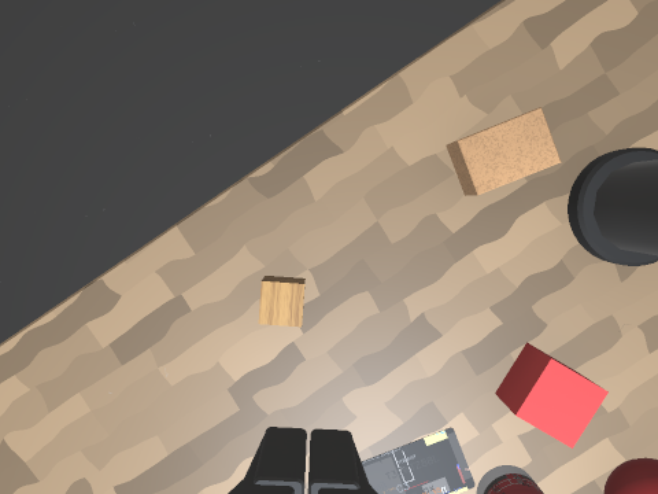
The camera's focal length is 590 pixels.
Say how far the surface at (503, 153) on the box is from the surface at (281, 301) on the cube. Around 7.6 in.
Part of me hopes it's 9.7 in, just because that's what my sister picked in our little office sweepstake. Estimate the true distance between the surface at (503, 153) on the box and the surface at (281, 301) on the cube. Just about 7.6 in.
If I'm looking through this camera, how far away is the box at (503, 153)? Close to 16.7 in.
